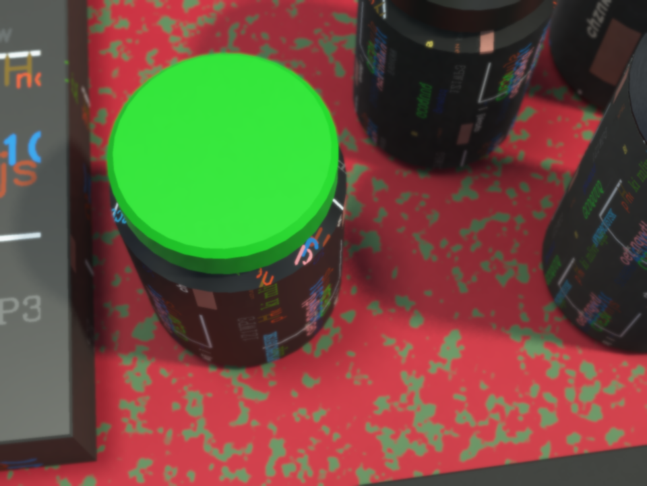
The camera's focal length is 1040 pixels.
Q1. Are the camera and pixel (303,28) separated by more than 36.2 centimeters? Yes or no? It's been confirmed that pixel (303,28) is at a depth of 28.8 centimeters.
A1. no

